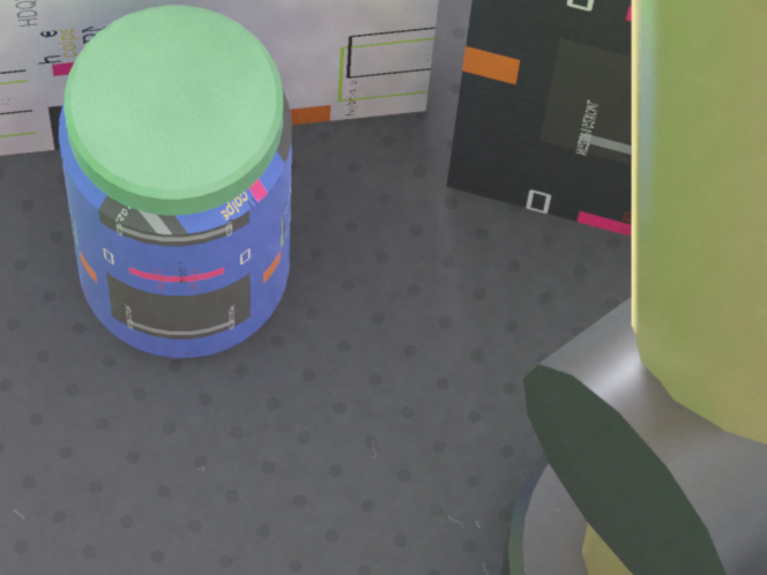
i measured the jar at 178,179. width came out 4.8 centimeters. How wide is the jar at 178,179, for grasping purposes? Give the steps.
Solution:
True size ≈ 4.8 cm (from the question)
So the width is 4.8 cm.
